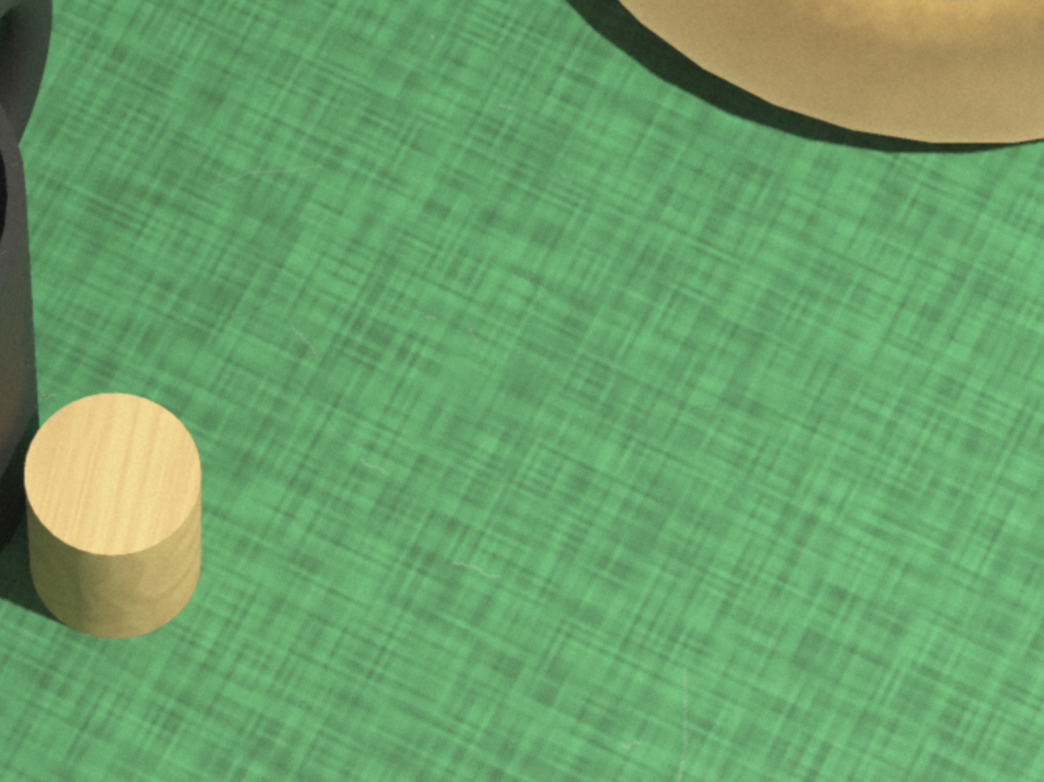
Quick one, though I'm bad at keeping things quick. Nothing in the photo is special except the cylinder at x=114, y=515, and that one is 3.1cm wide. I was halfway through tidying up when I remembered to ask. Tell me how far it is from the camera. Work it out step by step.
Real size ≈ 3.1 cm (from the question)
Opposite edges: (28, 516), (200, 516)
Apparent size = 200 - 28 = 172 px
Focal length ≈ 6610 px
Distance = focal length * real size / apparent size = 6610 * 3.1 / 172 = 119.1 cm
